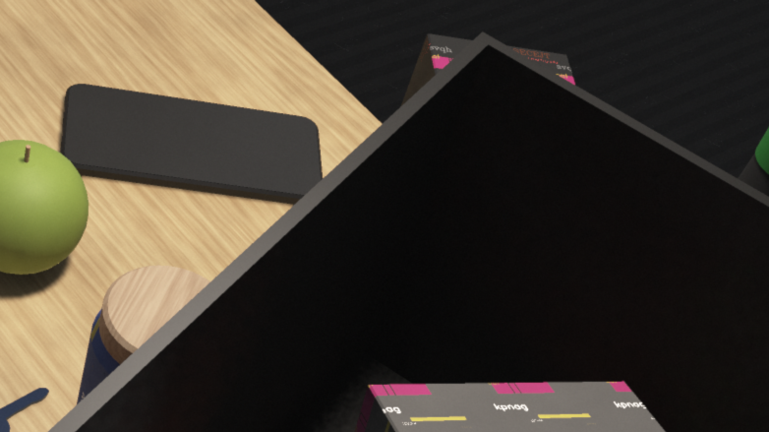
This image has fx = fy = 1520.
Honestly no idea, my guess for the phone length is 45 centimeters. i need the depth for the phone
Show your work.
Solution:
True size ≈ 15.7 cm
Opposite edges: (63, 126), (320, 163)
Size in pixels = √((320 - 63)² + (163 - 126)²) = 260 px
Depth = focal length · true size / size in pixels = 1520 · 15.7 / 260 = 91.8 cm
